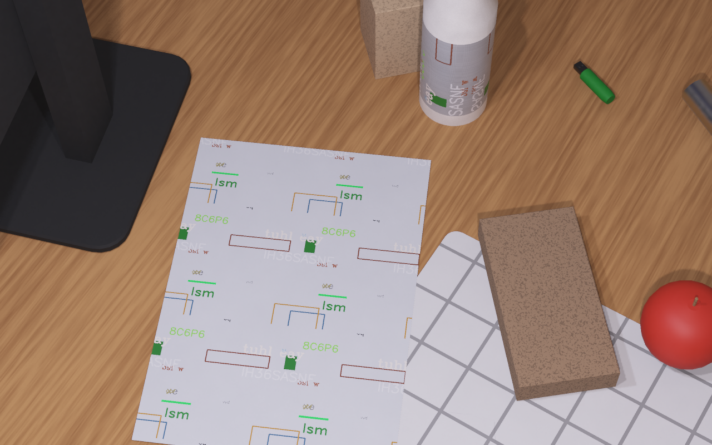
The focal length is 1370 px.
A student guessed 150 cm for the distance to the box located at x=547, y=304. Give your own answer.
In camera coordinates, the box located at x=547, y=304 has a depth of 112.3 cm.
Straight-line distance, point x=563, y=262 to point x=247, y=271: 26.7 cm.
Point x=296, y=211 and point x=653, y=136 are 33.2 cm apart.
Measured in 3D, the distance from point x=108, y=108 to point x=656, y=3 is 53.3 cm.
